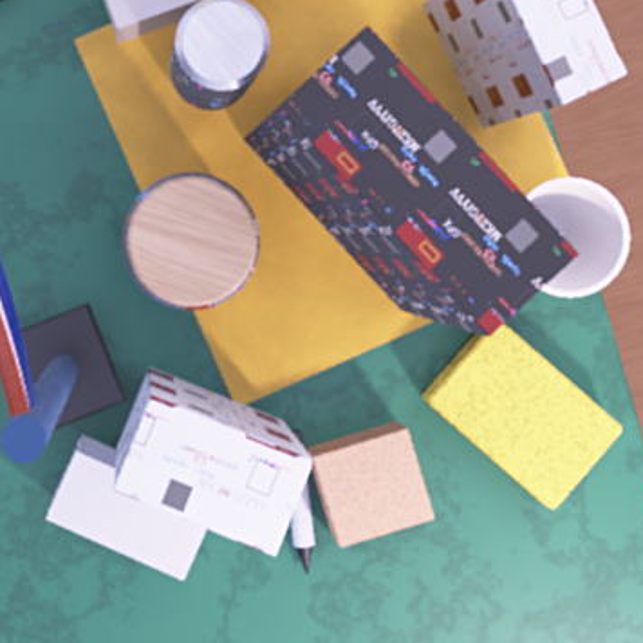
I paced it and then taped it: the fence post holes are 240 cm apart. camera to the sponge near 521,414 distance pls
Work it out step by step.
True size ≈ 6.9 cm
Opposite edges: (486, 452), (557, 370)
Apparent size = sqrt((557 - 486)^2 + (452 - 370)^2) = 108 px
Focal length ≈ 1340 px
Depth = focal length * true size / apparent size = 1340 * 6.9 / 108 = 85.6 cm
